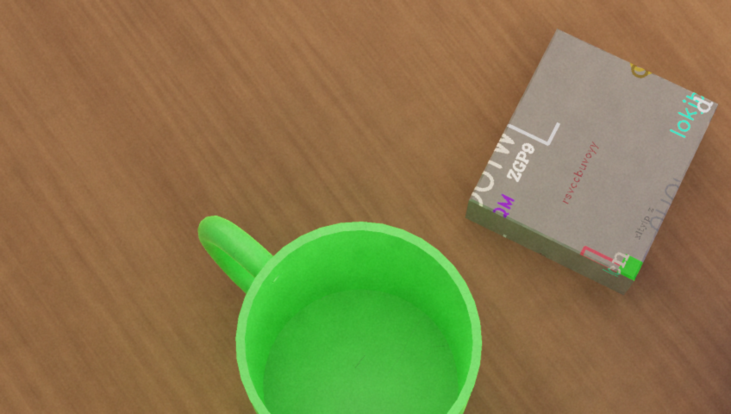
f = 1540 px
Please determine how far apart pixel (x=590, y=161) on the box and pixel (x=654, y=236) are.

Approximately 1.5 inches

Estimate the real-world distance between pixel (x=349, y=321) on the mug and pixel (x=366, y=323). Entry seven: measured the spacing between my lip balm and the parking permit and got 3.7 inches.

Approximately 0.3 inches

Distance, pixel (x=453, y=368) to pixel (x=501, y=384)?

Approximately 0.8 inches

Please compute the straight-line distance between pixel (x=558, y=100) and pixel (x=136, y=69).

Approximately 6.9 inches

